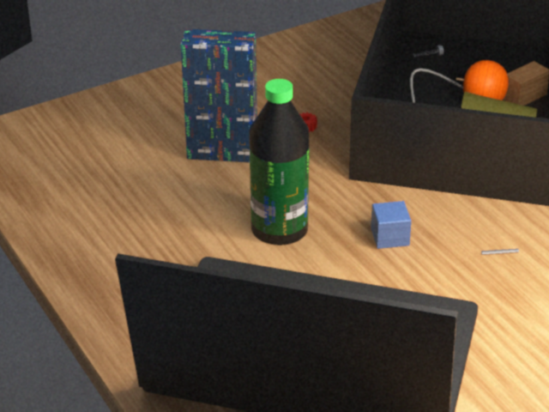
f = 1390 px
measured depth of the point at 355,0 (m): 3.56
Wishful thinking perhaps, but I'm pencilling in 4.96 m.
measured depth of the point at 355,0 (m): 3.56
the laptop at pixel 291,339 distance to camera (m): 1.31
